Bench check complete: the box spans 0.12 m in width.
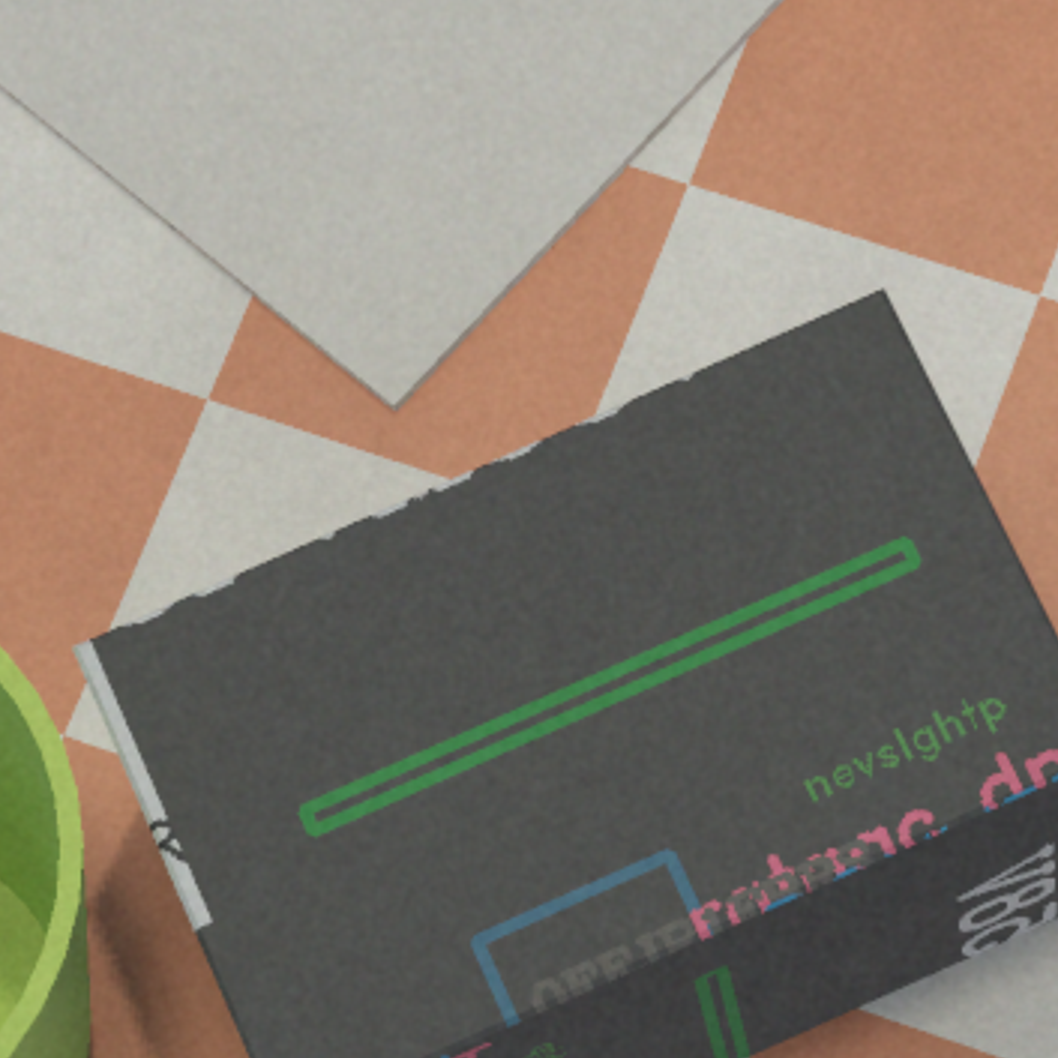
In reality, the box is 0.12 m wide.
